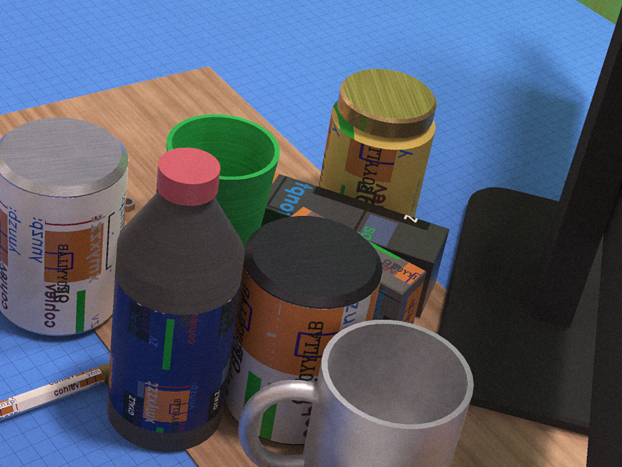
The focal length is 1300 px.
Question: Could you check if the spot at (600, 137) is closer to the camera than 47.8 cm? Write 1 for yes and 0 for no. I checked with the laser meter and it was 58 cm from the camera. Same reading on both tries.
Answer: 0

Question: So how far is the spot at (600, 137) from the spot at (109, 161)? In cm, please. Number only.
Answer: 21.8

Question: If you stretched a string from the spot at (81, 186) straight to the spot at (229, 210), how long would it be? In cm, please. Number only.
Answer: 7

